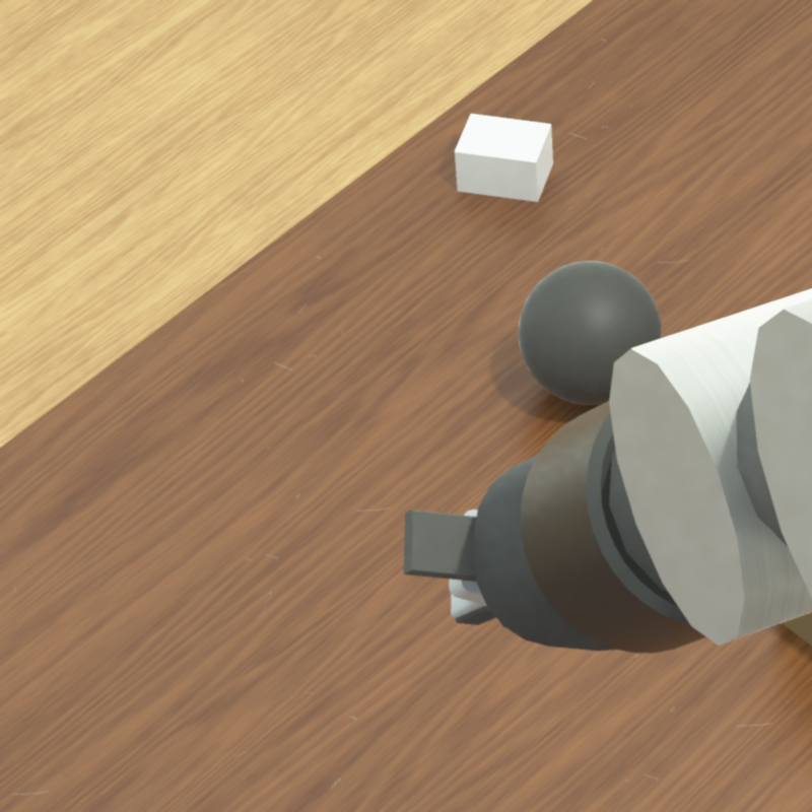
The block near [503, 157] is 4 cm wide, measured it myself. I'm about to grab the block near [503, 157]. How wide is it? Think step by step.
True size ≈ 4.0 cm, as given
So the width is 4.0 cm.
